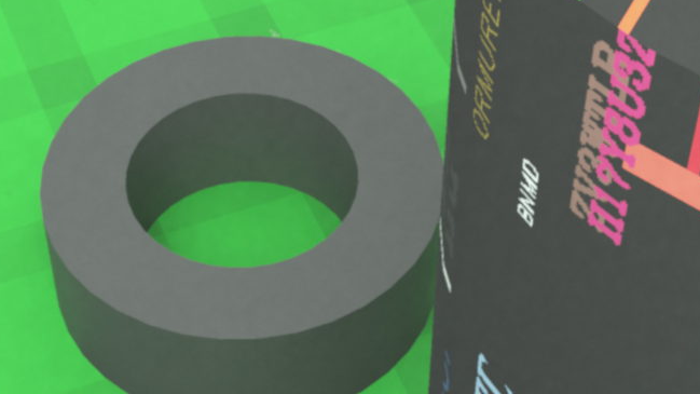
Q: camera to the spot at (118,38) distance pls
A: About 29.8 centimeters.
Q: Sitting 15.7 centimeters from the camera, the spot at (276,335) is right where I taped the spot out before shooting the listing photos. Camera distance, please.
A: From what you told me, 15.7 centimeters.
